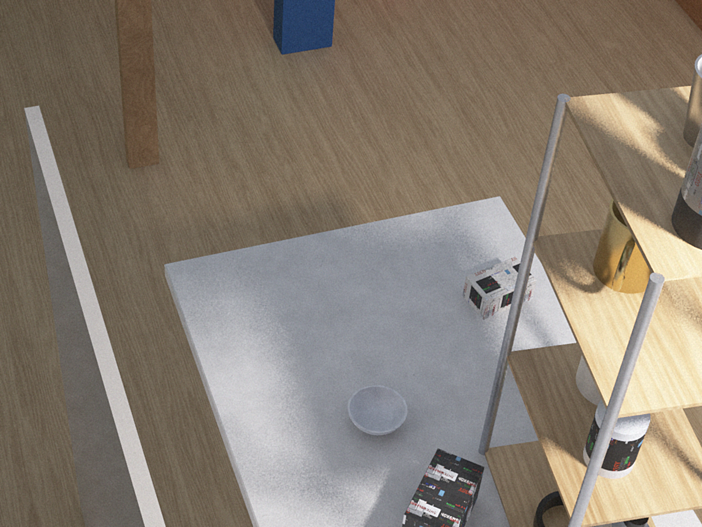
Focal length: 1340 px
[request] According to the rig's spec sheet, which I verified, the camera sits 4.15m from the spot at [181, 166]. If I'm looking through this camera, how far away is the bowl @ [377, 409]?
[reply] The depth is 2.52m.
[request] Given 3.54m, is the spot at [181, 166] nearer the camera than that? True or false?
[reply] False
